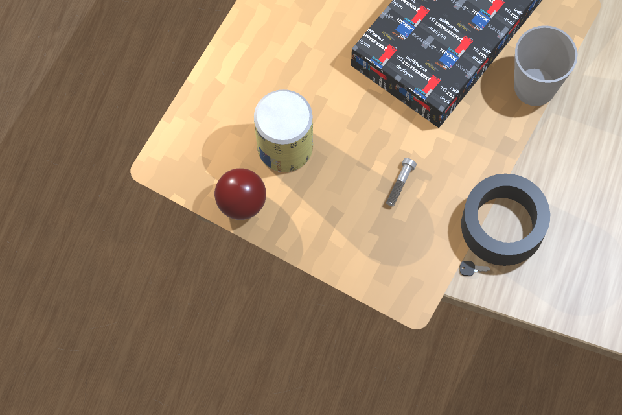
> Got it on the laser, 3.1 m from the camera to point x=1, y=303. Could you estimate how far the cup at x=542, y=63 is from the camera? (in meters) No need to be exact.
2.4 m from the camera.
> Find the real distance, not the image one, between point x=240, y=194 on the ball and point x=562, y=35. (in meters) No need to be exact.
0.5 m
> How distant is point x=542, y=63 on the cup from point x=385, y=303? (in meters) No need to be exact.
It comes to 0.5 m.
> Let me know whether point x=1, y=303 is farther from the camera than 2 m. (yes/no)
yes
